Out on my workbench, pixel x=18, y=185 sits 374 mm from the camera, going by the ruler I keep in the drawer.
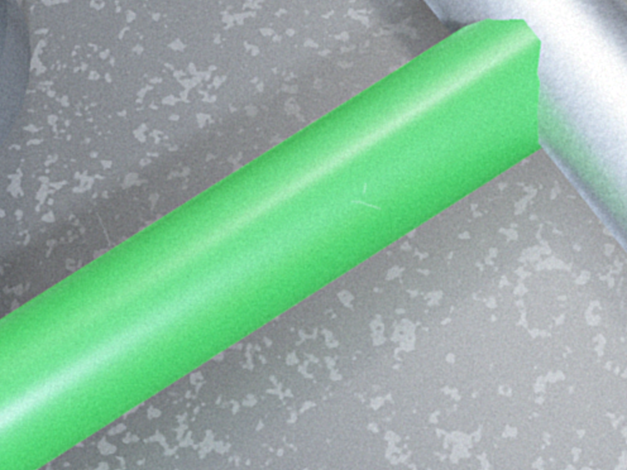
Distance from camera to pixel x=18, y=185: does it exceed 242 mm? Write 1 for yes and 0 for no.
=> 1
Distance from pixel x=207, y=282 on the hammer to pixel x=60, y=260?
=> about 44 mm
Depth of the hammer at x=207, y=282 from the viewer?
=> about 332 mm
